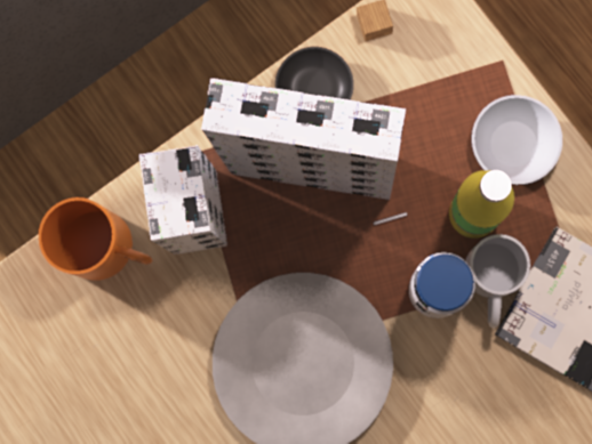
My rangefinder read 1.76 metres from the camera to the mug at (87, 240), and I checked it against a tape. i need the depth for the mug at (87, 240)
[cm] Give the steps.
Distance from the camera = 176.0 cm (from the question)
Answer: 176.0 cm
